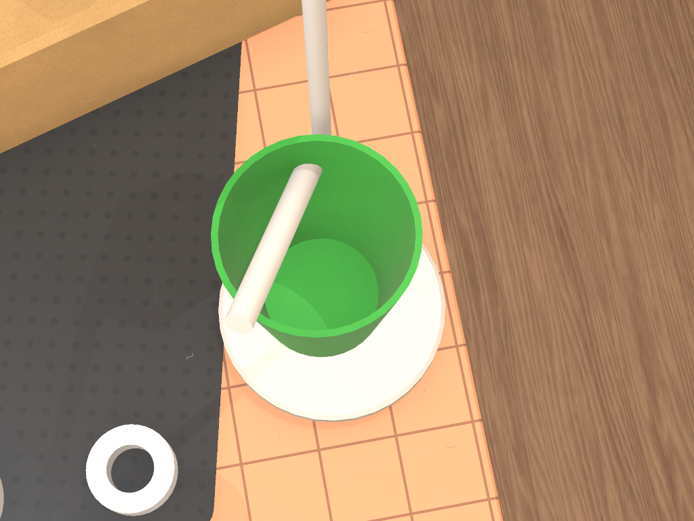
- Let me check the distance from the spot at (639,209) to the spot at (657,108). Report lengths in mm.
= 157
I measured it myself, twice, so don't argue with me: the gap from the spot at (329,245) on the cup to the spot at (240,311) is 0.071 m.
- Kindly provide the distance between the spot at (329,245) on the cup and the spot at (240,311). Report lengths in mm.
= 71
